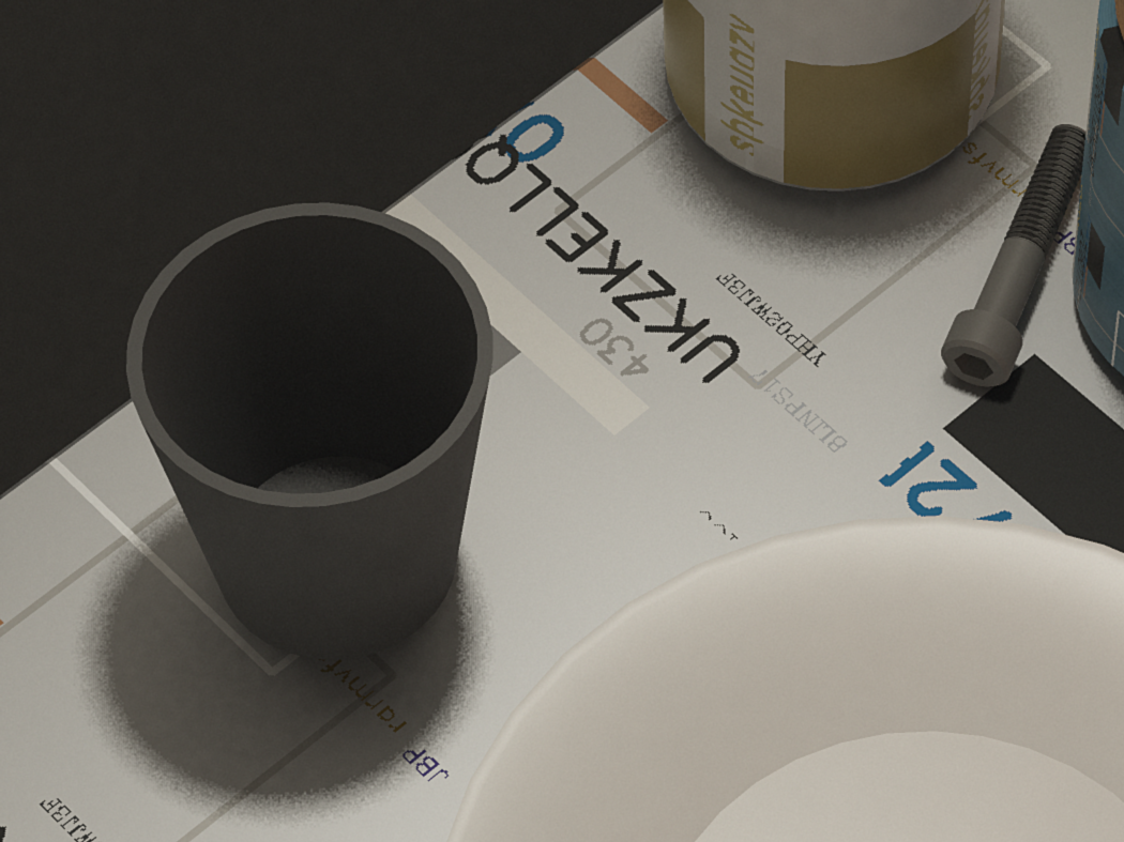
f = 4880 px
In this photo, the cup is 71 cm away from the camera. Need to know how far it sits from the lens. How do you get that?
Distance = 71.0 cm (as stated)
No estimate is needed, so the answer is 71.0 cm.
